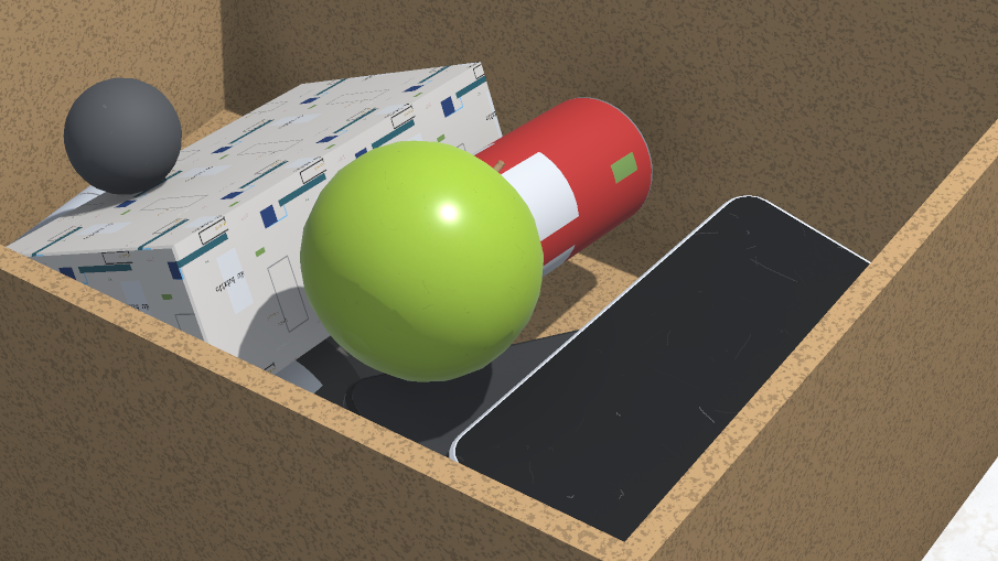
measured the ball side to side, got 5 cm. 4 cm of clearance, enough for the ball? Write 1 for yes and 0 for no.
0
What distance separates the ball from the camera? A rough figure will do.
90 cm
